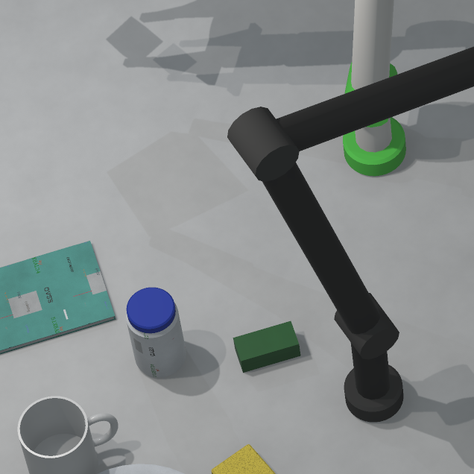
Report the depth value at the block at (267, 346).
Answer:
4.4 metres
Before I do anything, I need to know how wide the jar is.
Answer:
0.06 metres
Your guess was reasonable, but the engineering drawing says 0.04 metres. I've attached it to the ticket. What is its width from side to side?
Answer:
0.04 metres
